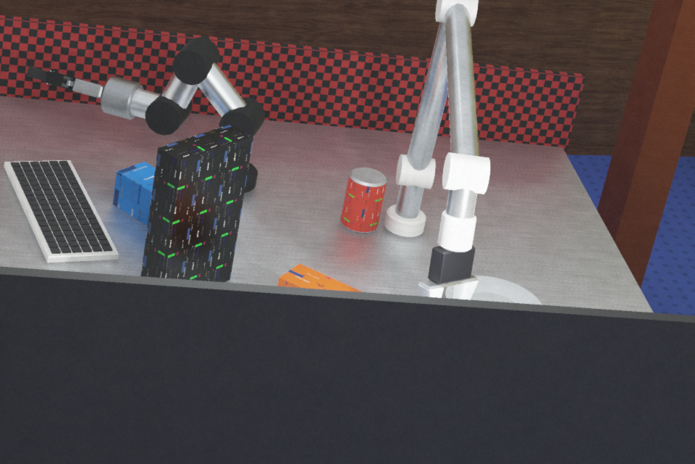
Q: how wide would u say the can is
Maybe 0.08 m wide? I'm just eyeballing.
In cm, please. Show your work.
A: Depth ≈ 335.3 cm
Endpoints: (344, 196), (381, 204)
Size in the image = √((381 − 344)² + (204 − 196)²) = 38 px
Focal length ≈ 1740 px
True size = depth × size in the image ÷ focal length = 335.3 × 38 ÷ 1740 = 7.3 cm
